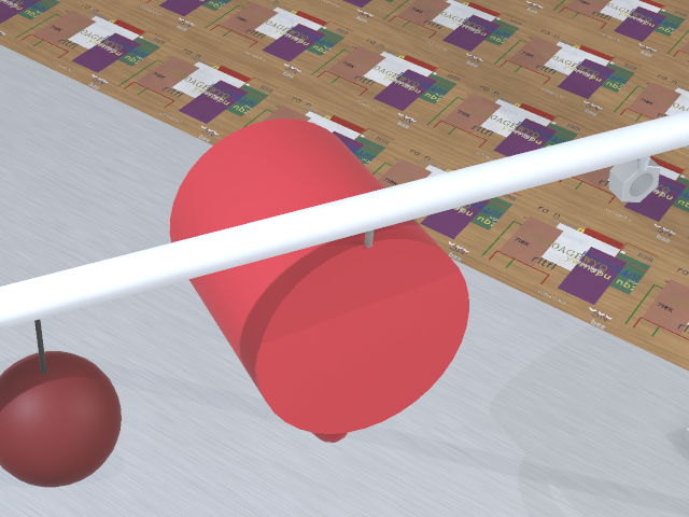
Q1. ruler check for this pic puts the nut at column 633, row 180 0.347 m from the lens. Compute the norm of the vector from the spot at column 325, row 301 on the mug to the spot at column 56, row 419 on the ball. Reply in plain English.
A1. Taking depth into account, the spot at column 325, row 301 on the mug and the spot at column 56, row 419 on the ball are 0.071 m apart.

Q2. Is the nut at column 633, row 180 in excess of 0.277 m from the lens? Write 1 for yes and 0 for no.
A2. 1

